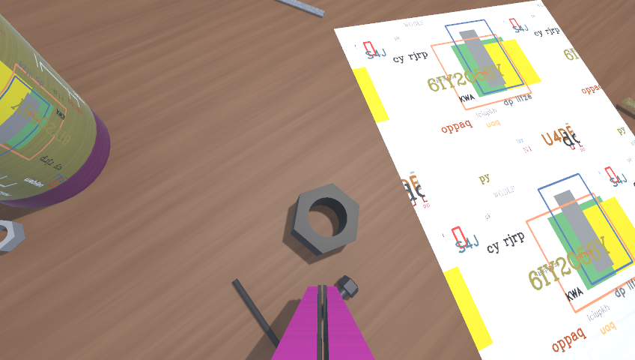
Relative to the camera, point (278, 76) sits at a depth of 0.193 m.
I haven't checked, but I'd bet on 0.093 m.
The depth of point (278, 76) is 0.193 m.
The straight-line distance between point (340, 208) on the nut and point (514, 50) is 0.21 m.
